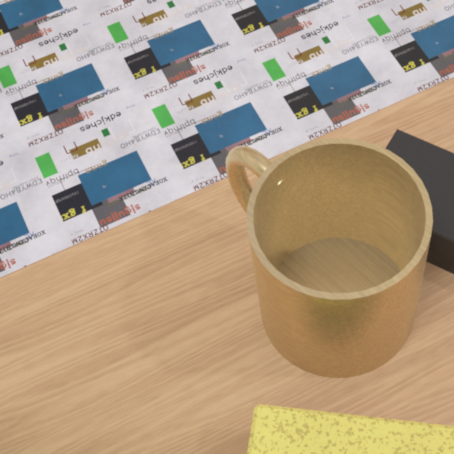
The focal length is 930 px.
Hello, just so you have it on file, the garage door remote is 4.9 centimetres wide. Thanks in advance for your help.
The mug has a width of 8 centimetres.
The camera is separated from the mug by 50.2 centimetres.
